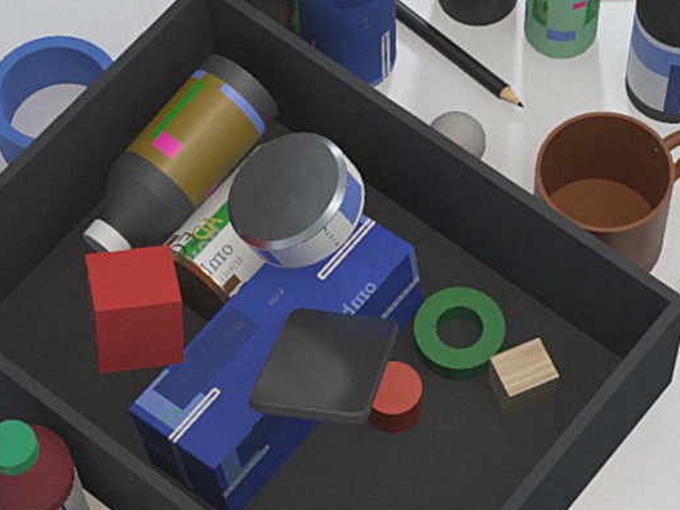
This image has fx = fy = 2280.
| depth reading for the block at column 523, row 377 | 1.48 metres |
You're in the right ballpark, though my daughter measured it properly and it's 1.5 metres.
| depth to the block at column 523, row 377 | 1.5 metres |
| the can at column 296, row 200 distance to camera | 1.47 metres |
